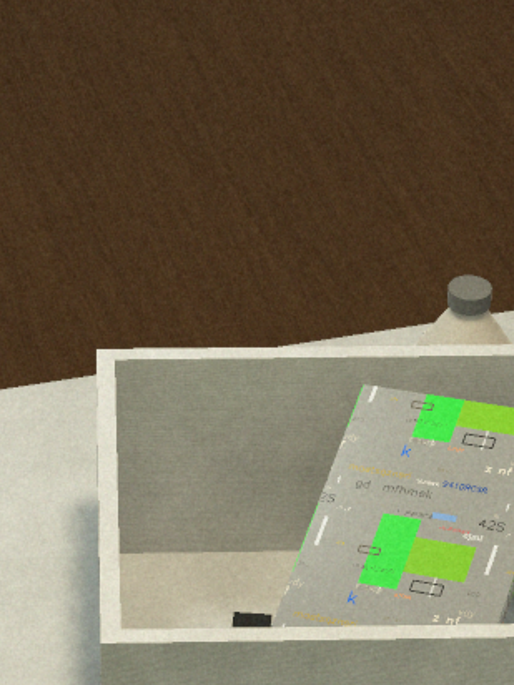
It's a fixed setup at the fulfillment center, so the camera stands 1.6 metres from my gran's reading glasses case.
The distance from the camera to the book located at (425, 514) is 2.19 metres.
